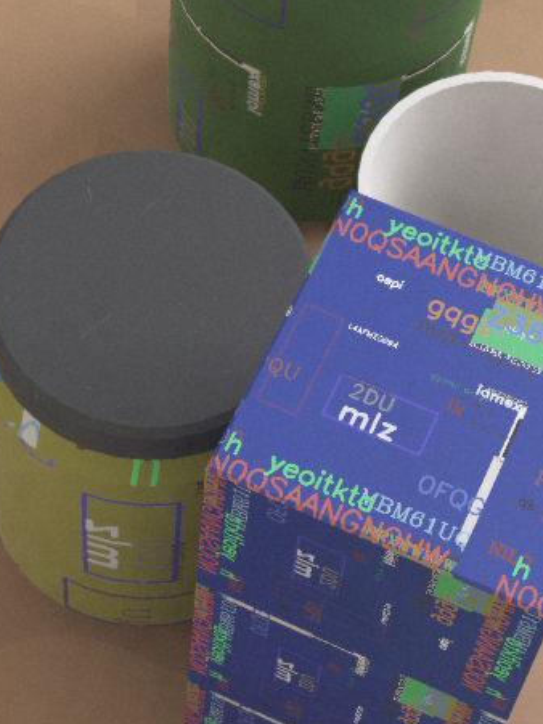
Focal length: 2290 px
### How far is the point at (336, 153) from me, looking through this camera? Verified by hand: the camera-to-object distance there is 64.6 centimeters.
64.6 centimeters

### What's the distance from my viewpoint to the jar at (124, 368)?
52.8 centimeters

